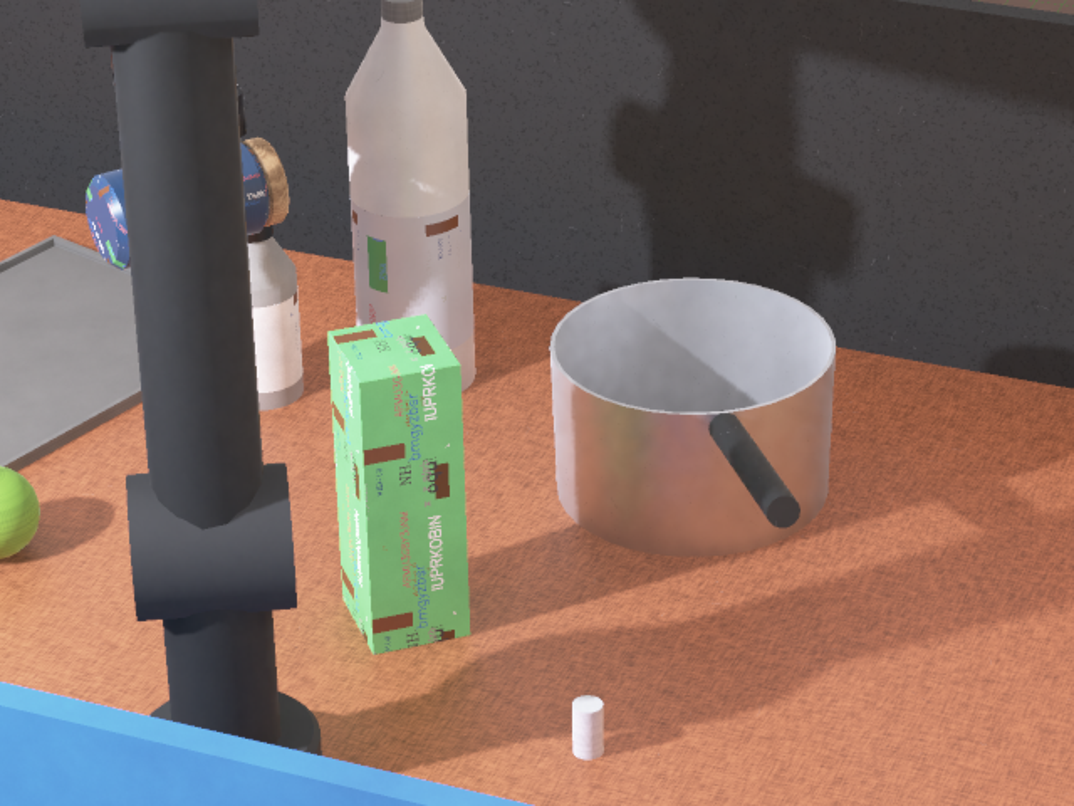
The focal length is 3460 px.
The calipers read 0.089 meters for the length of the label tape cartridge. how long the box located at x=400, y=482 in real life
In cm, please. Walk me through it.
Depth ≈ 227.8 cm
Opposite edges: (392, 321), (411, 645)
Apparent size = sqrt((411 - 392)^2 + (645 - 321)^2) = 325 px
Physical size = depth * apparent size / focal length = 227.8 * 325 / 3460 = 21.4 cm
